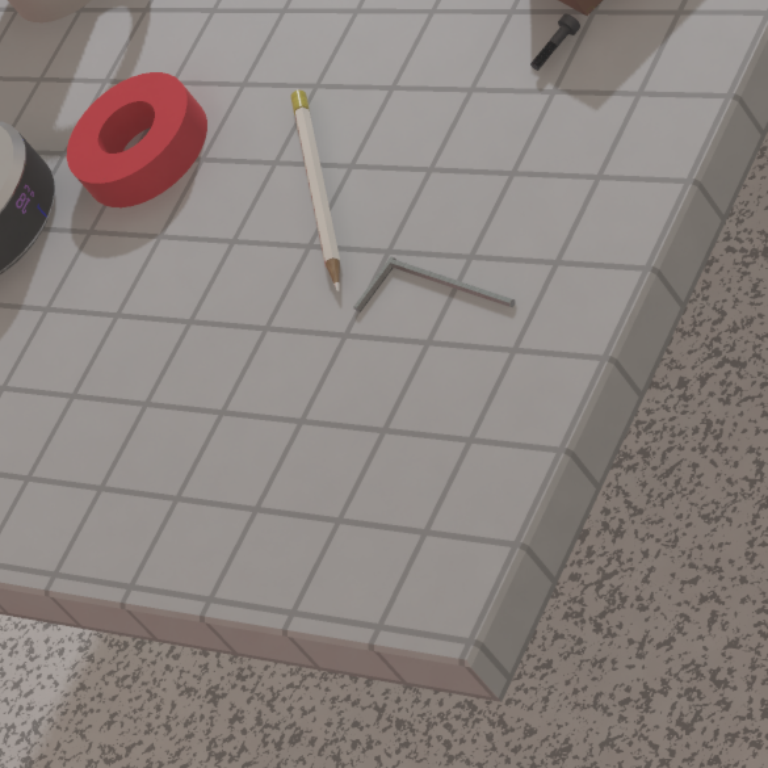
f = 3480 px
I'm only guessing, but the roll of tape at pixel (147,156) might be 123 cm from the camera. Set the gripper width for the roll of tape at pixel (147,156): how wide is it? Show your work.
Distance ~ 165.1 cm
Edge pixels: (84, 186), (189, 94)
Apparent size = sqrt((189 - 84)**2 + (186 - 94)**2) = 140 px
True size = distance * apparent size / focal length = 165.1 * 140 / 3480 = 6.6 cm
